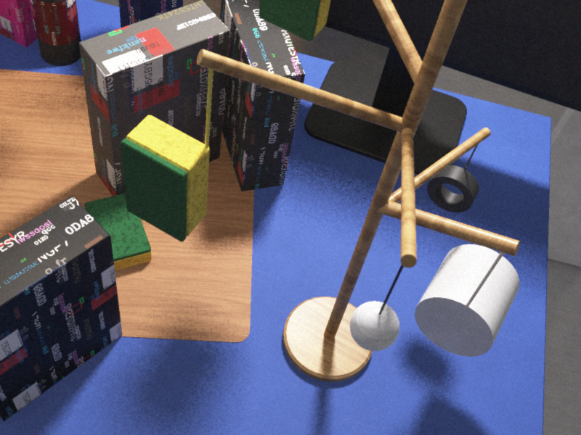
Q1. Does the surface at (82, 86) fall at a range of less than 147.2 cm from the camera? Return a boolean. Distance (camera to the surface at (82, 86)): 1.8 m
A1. False

